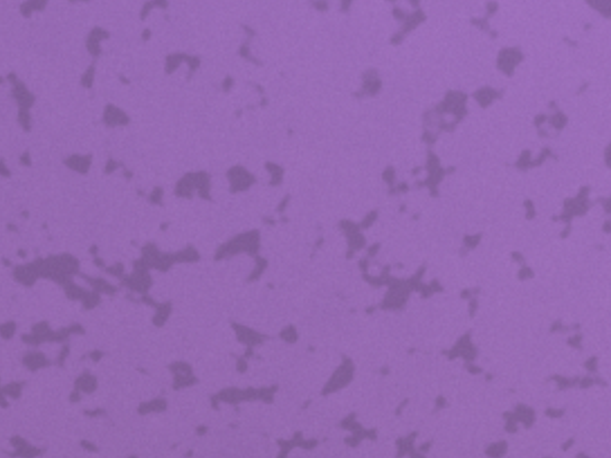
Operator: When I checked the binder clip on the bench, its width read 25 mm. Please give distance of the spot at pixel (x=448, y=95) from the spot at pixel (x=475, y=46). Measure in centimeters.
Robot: 0.8 centimetres
